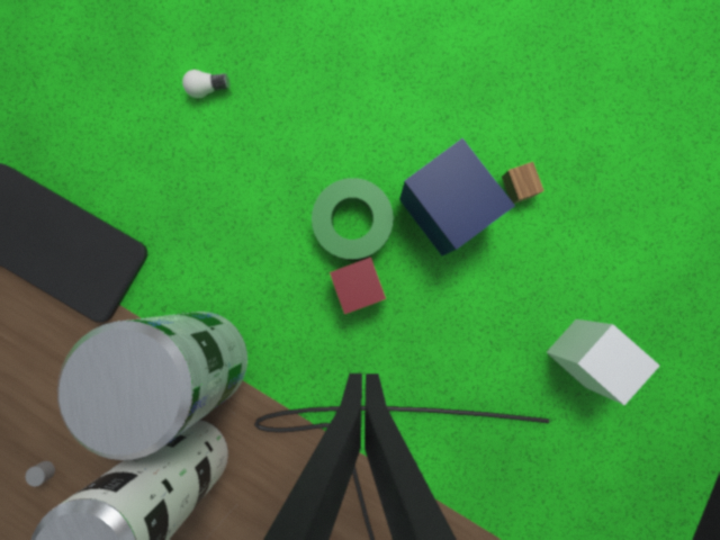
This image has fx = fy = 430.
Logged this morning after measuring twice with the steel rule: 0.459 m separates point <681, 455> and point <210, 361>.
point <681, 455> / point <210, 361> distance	0.459 m.
